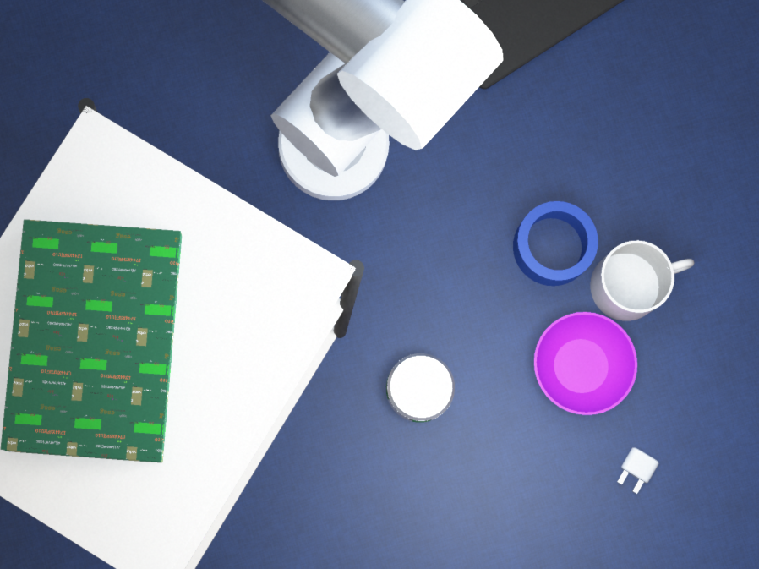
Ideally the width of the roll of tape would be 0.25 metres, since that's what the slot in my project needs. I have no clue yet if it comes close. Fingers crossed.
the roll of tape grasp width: 0.11 metres
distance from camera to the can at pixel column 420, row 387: 2.18 metres
